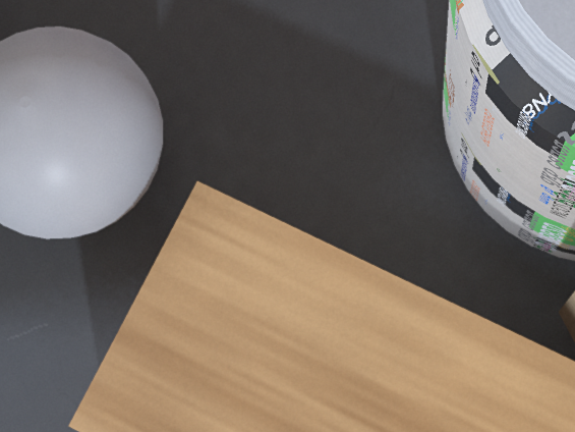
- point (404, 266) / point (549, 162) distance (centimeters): 7.6
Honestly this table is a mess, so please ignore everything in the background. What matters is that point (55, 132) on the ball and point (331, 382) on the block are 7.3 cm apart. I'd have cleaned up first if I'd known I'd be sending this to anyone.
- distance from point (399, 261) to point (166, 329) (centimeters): 6
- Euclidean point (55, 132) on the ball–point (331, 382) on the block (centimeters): 7.3
